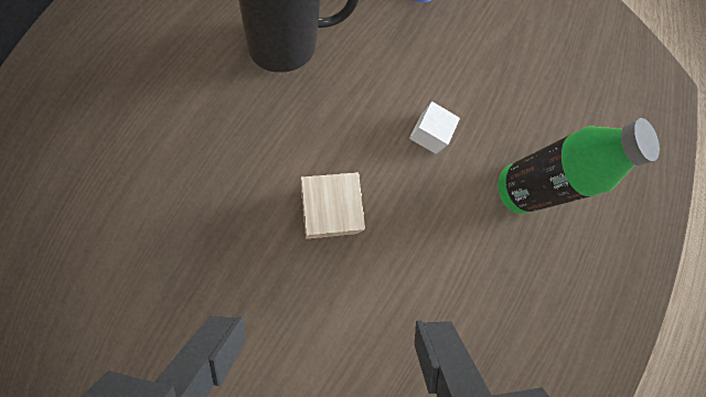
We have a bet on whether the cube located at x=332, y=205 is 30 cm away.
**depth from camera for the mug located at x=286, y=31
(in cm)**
26.3 cm

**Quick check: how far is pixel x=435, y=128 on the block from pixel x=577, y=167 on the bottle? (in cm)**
12.8 cm

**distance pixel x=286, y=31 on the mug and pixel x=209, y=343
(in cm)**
24.4 cm

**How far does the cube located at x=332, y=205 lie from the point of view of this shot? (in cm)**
26.7 cm

